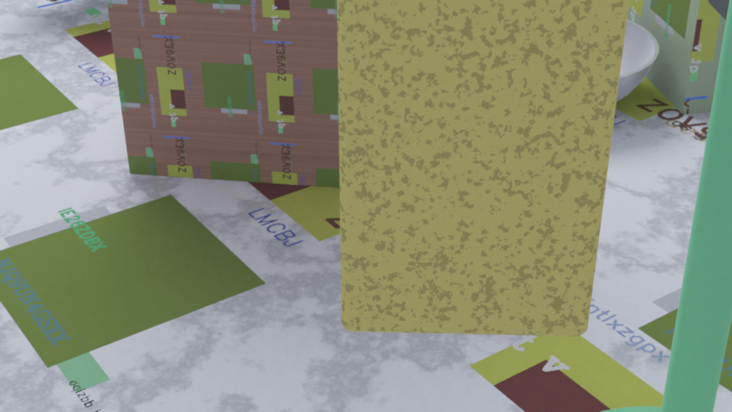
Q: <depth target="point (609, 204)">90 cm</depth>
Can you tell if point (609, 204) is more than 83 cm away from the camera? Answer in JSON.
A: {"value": true}
